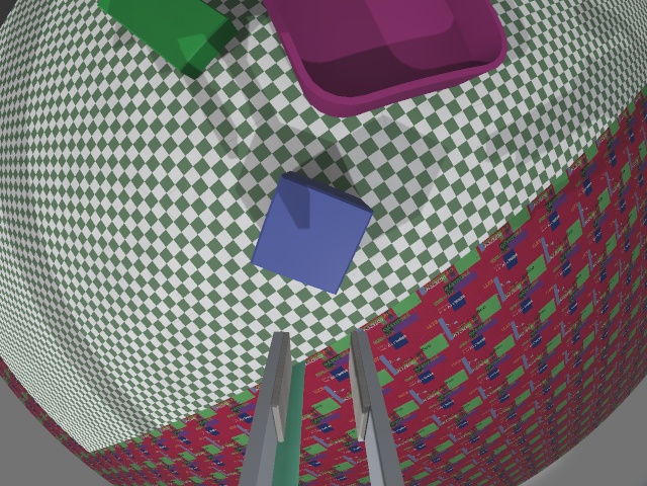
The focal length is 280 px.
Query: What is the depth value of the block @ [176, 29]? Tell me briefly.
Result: Around 12.9 cm.
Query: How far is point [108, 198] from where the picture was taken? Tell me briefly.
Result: Its depth is about 18.5 cm.
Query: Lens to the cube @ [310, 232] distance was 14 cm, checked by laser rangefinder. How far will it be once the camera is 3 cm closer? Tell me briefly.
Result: That comes to 11 cm.
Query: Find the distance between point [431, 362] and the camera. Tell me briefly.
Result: The depth is 125 cm.
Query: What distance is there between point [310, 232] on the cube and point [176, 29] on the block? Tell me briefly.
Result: I get 15.5 cm.
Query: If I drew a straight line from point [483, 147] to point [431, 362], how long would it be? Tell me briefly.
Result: 133 cm
